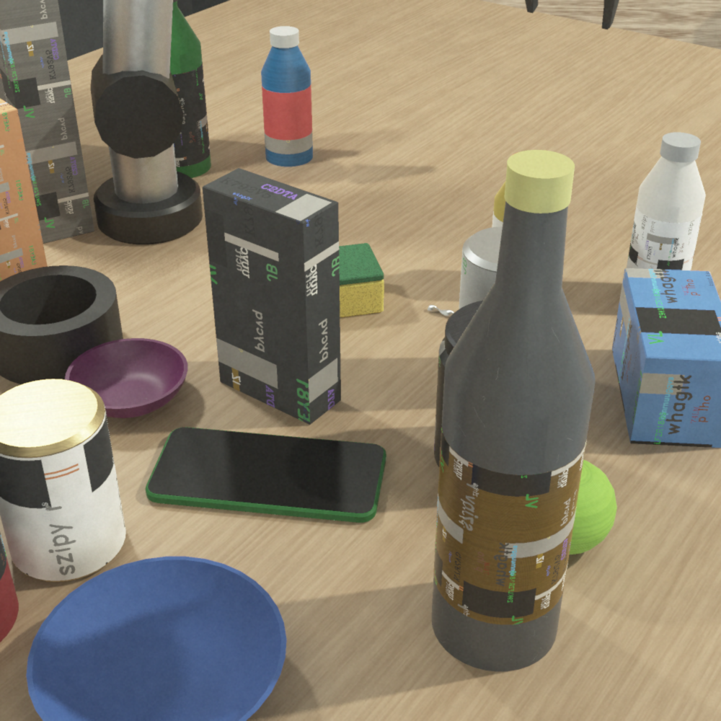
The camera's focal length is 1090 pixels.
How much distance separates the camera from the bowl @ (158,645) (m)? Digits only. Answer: 0.641
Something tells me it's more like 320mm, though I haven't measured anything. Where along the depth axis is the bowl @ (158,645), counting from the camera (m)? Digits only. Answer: 0.641
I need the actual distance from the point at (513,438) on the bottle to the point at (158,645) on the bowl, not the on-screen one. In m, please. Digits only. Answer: 0.257
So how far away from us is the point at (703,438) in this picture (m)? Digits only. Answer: 0.791
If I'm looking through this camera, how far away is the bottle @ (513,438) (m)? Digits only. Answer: 0.531
